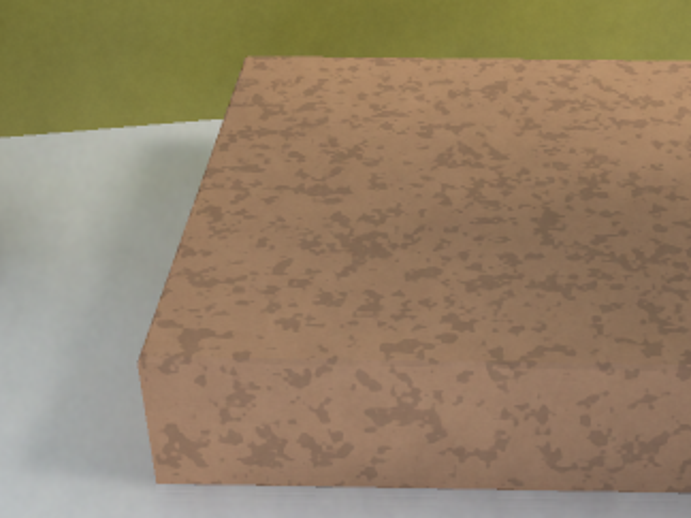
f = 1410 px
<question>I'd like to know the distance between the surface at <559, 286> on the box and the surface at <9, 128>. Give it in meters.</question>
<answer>My estimate is 0.188 metres.</answer>
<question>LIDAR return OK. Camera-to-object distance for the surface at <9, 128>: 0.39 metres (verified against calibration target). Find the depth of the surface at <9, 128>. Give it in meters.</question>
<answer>No need to estimate: it's 0.39 metres.</answer>
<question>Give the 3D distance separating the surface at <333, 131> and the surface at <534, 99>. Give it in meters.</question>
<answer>0.049 metres</answer>
